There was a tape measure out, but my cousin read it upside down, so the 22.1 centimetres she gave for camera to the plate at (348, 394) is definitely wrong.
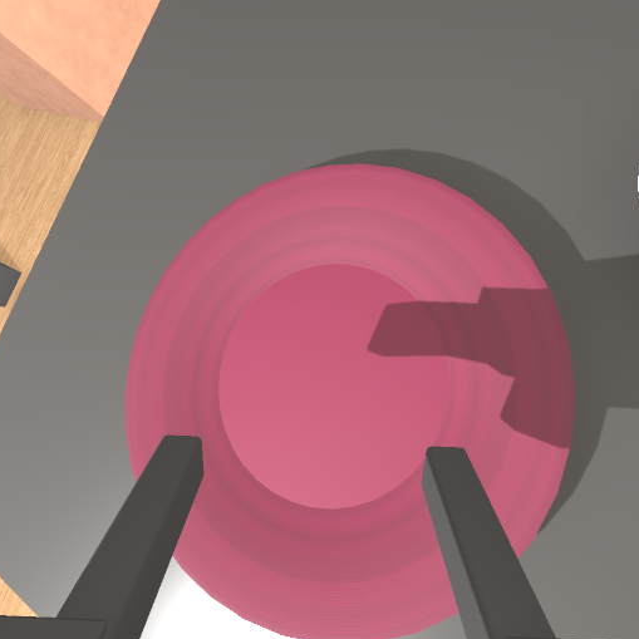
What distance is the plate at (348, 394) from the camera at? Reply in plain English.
The plate at (348, 394) sits 18.2 centimetres from the camera.

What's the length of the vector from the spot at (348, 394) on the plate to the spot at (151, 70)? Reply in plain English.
Taking depth into account, the spot at (348, 394) on the plate and the spot at (151, 70) are 25.6 centimetres apart.

